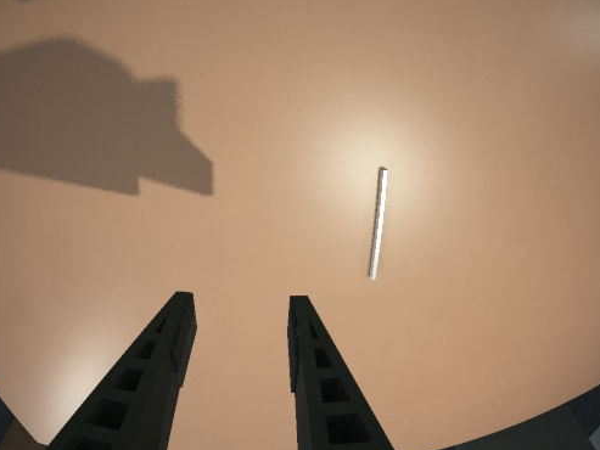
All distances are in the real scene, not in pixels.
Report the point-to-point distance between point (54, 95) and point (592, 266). Close to 46.2 cm.
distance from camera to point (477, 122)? Maybe 18.1 cm.
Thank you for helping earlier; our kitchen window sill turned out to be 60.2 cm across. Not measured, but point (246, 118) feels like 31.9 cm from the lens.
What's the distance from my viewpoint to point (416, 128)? Its depth is about 17.9 cm.
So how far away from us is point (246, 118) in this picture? Looks like 16.9 cm.
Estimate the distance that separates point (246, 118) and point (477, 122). Estimated: 13.8 cm.
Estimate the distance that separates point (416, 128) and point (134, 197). I'd say 16.8 cm.
